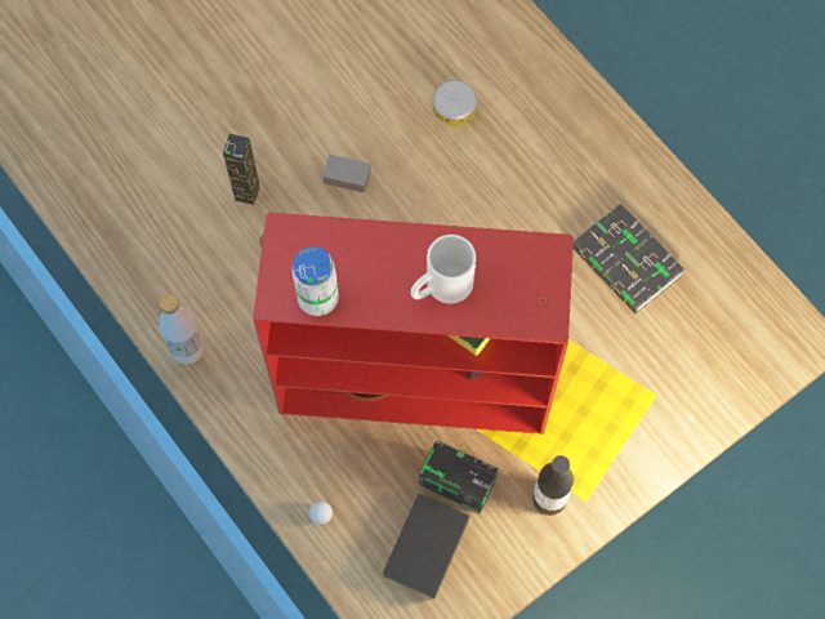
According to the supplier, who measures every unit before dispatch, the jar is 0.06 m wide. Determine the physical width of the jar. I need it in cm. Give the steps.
Actual size = 6.0 cm, as given
So the width is 6.0 cm.
